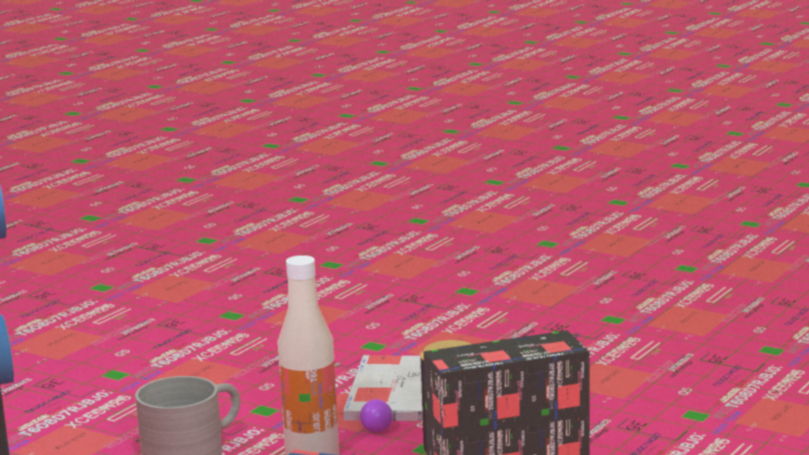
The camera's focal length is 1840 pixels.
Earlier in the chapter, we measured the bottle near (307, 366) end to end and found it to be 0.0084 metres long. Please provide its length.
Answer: Roughly 0.22 metres. The 0.0084 metres figure must have the wrong number or unit.
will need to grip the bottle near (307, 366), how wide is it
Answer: 0.06 metres.
